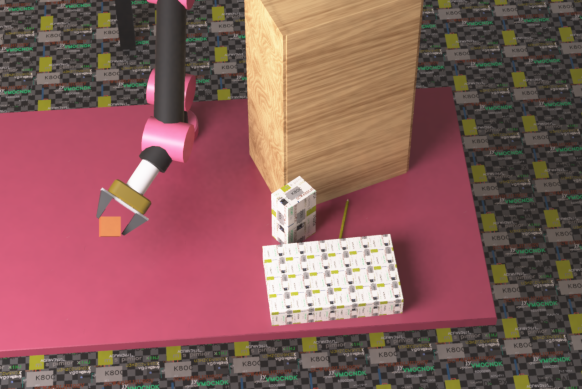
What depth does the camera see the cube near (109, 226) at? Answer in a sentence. Measured from the camera, the cube near (109, 226) is 3.51 metres away.
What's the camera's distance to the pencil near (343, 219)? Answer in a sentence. The z-distance from the camera to the pencil near (343, 219) is 3.76 metres.
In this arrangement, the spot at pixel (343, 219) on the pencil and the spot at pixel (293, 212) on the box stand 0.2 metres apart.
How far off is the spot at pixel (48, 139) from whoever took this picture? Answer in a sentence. In camera coordinates, the spot at pixel (48, 139) has a depth of 4.06 metres.
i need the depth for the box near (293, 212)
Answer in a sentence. The camera sees the box near (293, 212) at a depth of 3.73 metres.
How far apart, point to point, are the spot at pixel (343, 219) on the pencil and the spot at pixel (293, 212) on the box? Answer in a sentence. The vector from the spot at pixel (343, 219) on the pencil to the spot at pixel (293, 212) on the box has a length of 0.2 metres.
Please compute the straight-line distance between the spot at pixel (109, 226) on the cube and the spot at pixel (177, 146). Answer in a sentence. As the crow flies, the spot at pixel (109, 226) on the cube to the spot at pixel (177, 146) is 0.25 metres.
